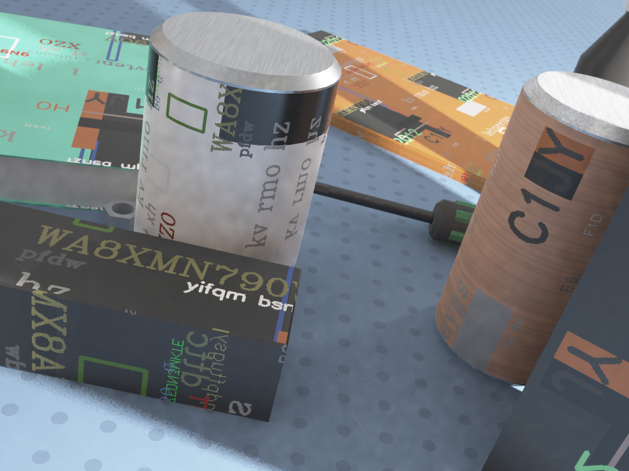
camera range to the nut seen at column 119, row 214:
342 millimeters
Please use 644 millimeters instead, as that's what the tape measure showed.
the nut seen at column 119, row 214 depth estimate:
644 millimeters
